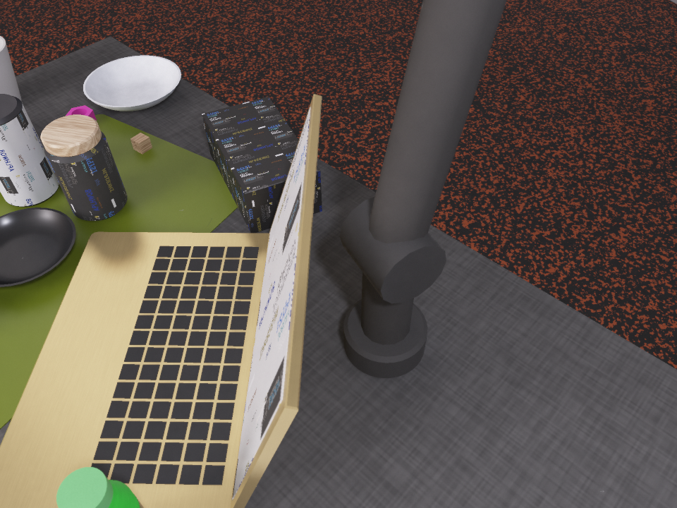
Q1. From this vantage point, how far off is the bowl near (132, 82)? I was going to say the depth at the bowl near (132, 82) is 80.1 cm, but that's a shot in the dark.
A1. 89.7 cm

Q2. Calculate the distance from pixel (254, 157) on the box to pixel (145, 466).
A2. 35.1 cm

